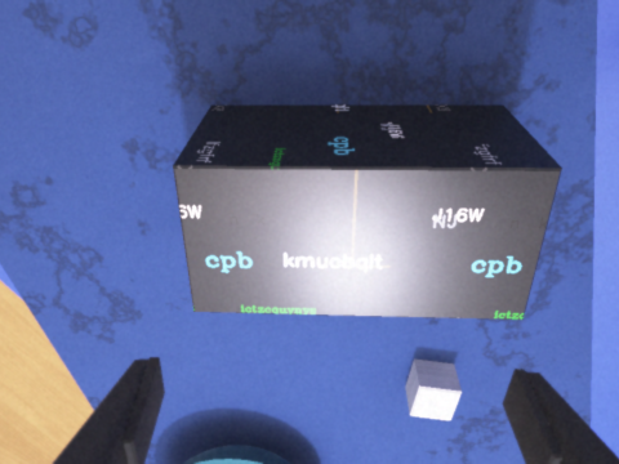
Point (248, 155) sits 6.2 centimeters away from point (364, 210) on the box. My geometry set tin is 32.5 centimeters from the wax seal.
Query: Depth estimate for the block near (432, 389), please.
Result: Roughly 40.2 centimeters.
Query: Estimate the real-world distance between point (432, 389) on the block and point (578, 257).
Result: Roughly 14.1 centimeters.
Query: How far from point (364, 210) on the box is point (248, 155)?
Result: 6.2 centimeters.
